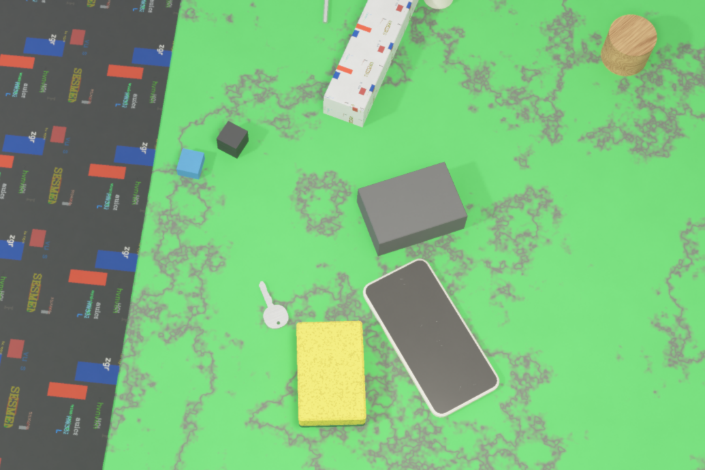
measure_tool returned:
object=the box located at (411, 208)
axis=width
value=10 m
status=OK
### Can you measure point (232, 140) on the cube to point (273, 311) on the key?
19 centimetres

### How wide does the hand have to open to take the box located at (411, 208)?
I think there's been a mix-up: it looks like 10 centimetres, not 10 m.

